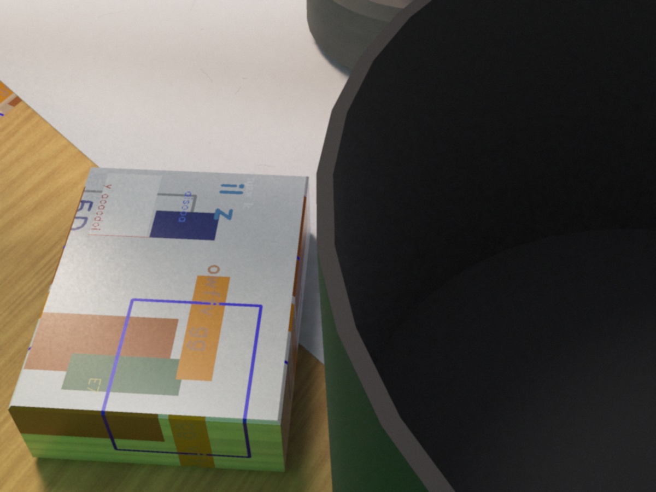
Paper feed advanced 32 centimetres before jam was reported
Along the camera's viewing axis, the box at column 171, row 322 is 25 centimetres out.
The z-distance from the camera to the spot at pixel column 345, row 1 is 34 centimetres.
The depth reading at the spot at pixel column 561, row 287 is 29 centimetres.
